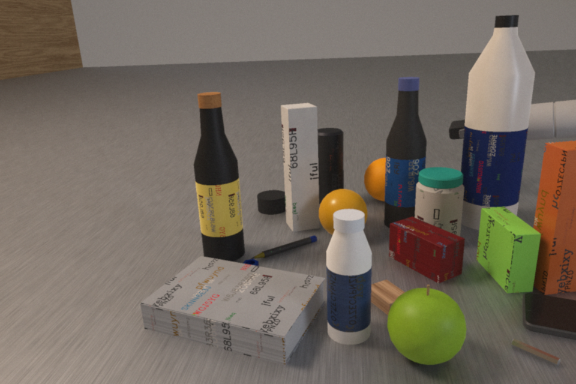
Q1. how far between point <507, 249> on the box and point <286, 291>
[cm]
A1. 26.3

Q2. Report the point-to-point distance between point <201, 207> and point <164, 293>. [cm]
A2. 14.8

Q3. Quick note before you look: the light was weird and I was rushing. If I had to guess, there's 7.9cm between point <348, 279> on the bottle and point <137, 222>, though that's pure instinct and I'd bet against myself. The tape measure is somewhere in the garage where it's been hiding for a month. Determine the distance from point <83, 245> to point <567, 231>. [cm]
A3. 66.8

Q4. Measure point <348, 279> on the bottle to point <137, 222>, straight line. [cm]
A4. 48.5

